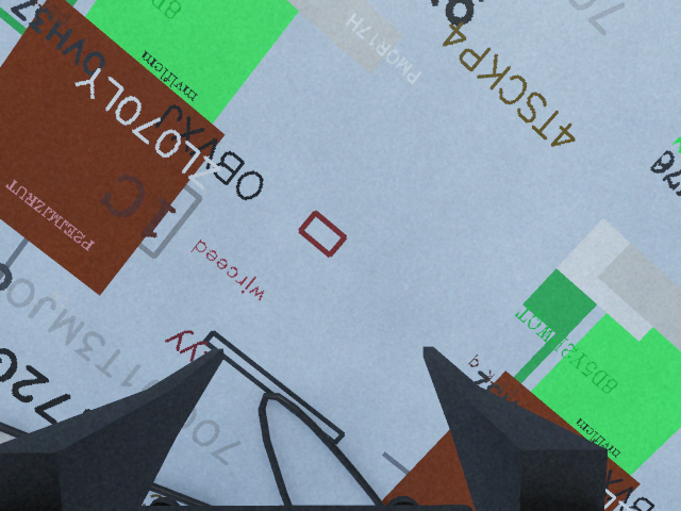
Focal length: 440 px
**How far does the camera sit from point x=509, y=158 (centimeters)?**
18.5 cm.

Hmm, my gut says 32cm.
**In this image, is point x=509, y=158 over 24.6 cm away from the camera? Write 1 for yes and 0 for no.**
0

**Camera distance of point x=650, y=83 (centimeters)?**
18.1 cm.

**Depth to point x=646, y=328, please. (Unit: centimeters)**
19.6 cm.

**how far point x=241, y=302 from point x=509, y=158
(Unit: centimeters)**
13 cm.

